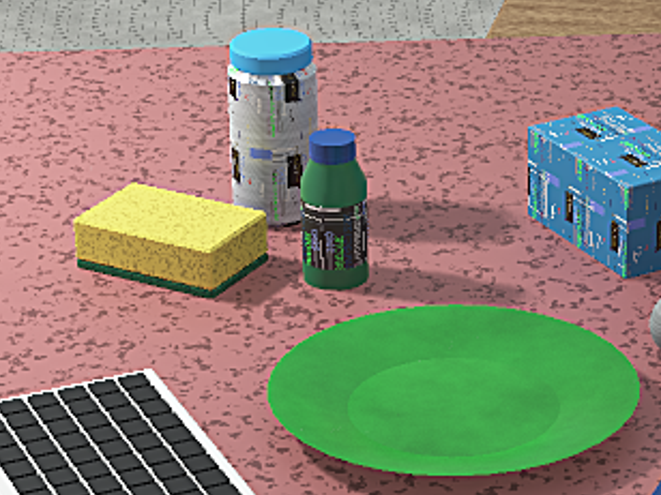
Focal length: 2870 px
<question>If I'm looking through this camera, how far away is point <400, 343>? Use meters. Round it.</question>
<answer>That's 1.8 m.</answer>
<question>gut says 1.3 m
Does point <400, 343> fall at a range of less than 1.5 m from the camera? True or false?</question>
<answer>False</answer>
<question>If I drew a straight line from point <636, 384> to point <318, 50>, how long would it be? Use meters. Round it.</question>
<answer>They're about 0.7 m apart.</answer>
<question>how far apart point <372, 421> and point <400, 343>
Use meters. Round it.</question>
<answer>~0.1 m</answer>
